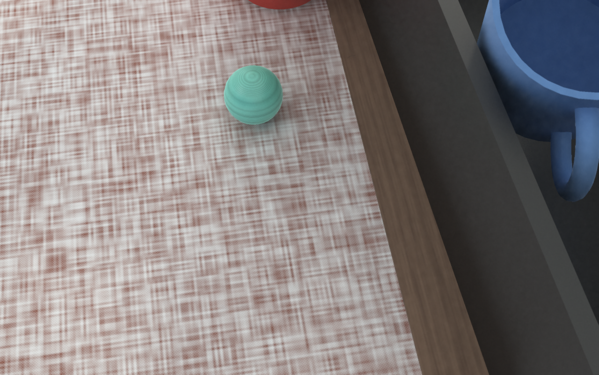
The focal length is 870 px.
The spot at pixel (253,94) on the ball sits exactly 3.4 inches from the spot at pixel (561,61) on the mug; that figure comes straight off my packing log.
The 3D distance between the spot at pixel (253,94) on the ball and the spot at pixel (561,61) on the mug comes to 3.4 inches.
